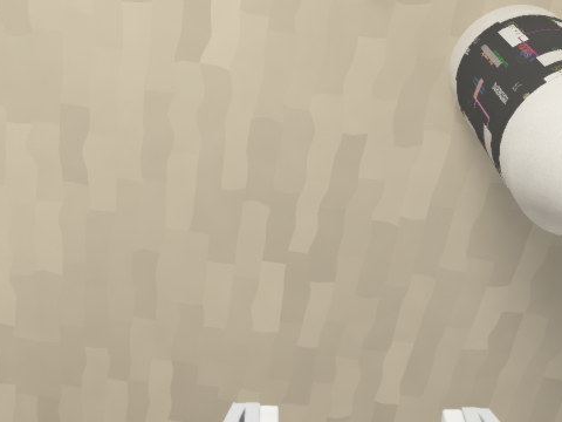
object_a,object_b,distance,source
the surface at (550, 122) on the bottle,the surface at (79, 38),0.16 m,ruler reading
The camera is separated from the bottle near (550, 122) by 0.177 m.
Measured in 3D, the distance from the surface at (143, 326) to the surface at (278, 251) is 0.07 m.
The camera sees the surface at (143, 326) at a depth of 0.312 m.
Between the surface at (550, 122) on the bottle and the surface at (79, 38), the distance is 0.16 m.
